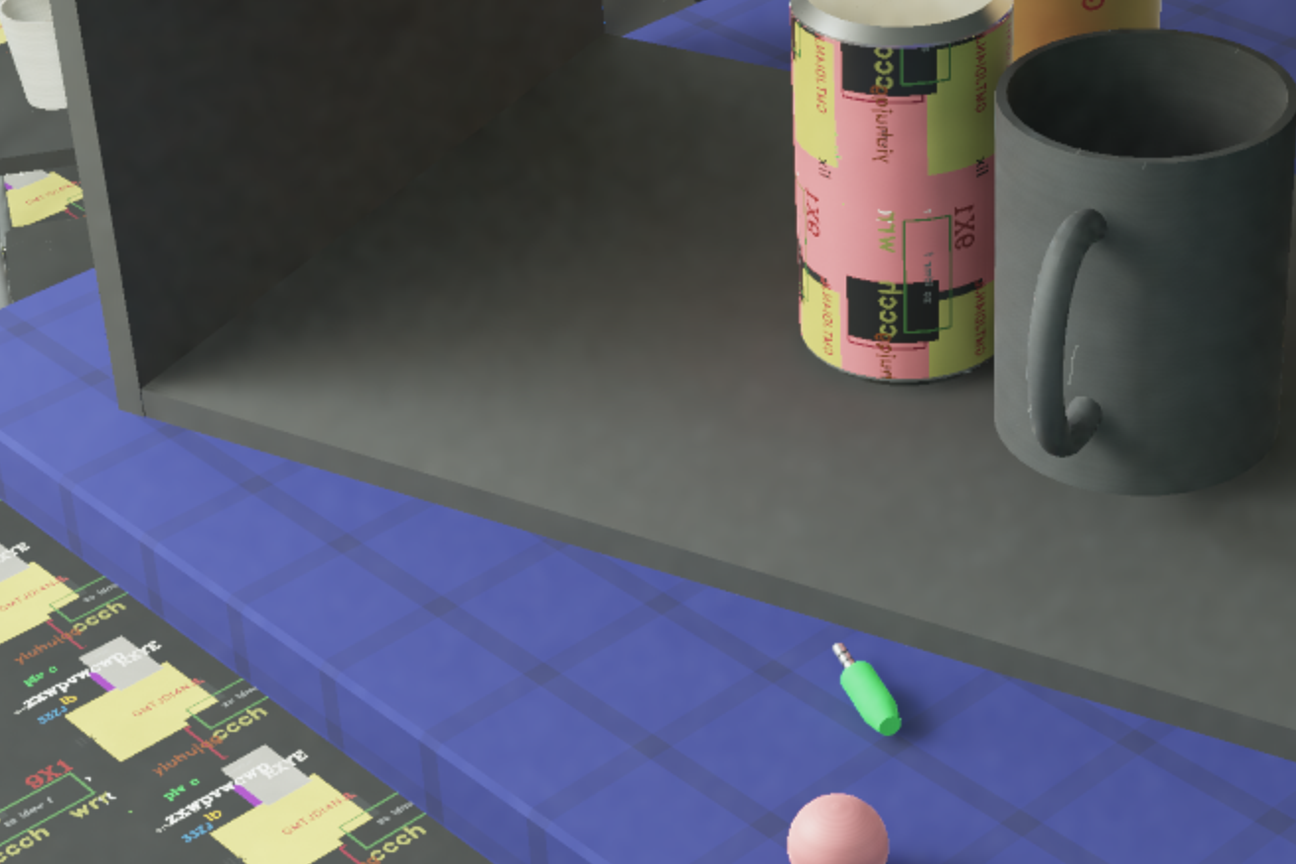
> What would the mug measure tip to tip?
13.7 cm
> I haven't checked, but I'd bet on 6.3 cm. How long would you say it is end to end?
13.7 cm
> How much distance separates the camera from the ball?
72.7 cm
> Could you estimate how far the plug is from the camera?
79.6 cm
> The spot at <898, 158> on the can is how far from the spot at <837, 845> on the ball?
23.2 cm
